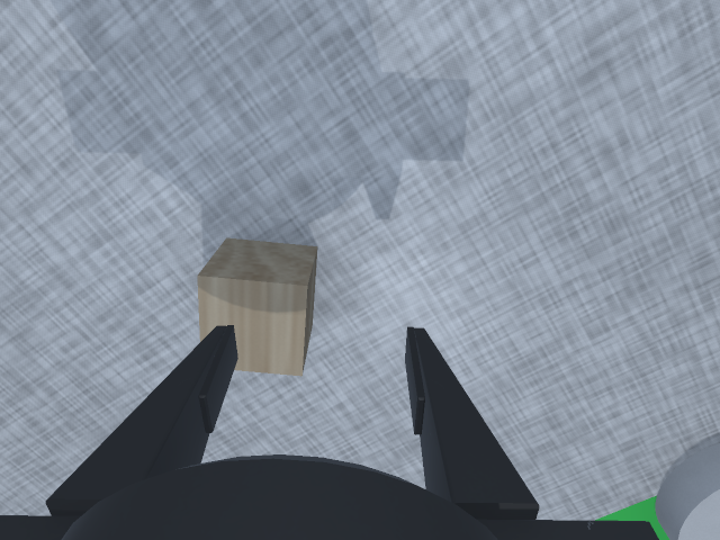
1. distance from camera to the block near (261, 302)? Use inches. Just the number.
6.1
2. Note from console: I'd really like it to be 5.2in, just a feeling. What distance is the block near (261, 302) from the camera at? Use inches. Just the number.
6.1
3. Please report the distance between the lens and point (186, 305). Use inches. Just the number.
7.7
